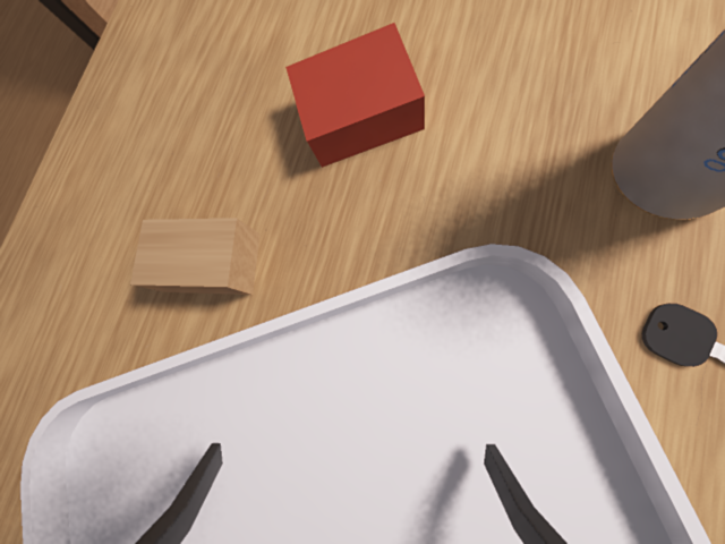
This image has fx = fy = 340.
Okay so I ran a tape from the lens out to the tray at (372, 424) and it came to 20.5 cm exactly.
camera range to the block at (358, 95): 22.1 cm
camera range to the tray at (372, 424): 20.5 cm
